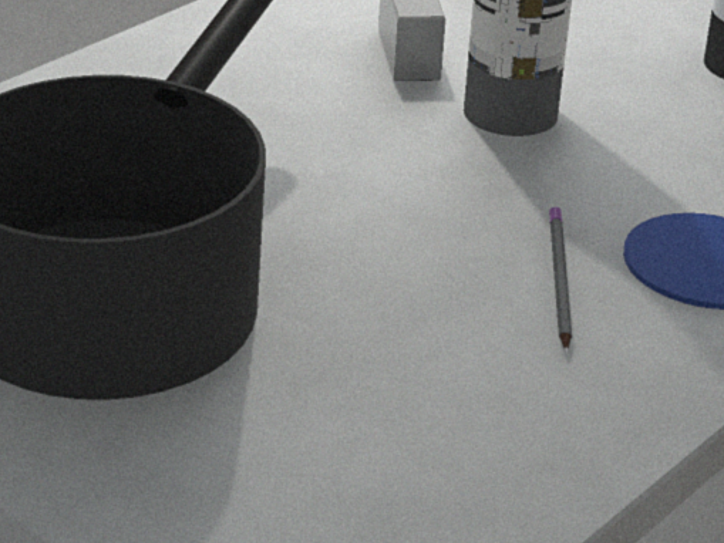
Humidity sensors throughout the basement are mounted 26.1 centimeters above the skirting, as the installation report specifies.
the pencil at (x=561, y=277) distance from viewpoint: 97.5 centimeters
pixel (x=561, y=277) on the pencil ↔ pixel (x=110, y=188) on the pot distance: 25.5 centimeters
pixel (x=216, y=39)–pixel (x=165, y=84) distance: 4.9 centimeters
